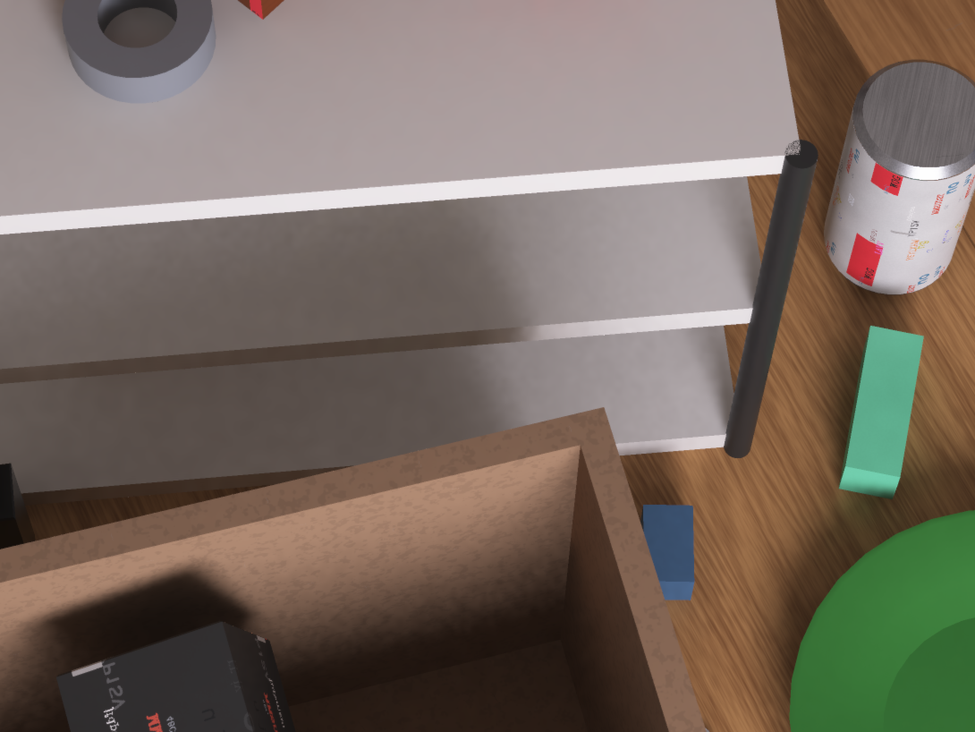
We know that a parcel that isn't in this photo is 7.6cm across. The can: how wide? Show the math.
Depth ≈ 134.0 cm
Edge pixels: (841, 155), (970, 198)
Span in pixels = √((970 - 841)² + (198 - 155)²) = 136 px
Focal length ≈ 2820 px
Actual span = depth × span in pixels / focal length = 134.0 × 136 / 2820 = 6.5 cm
